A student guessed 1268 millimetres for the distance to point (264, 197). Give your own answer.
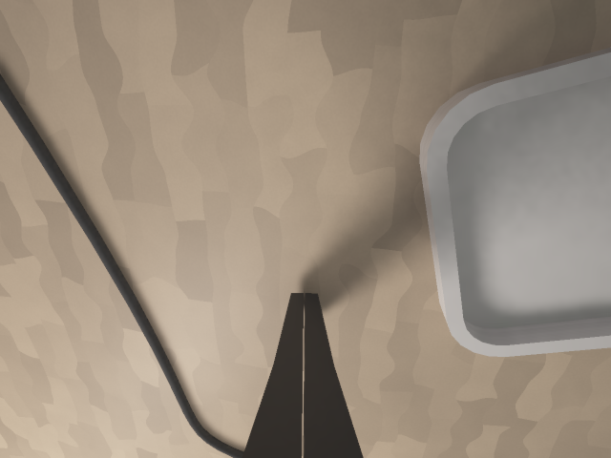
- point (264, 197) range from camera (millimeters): 126
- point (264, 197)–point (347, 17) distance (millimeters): 66
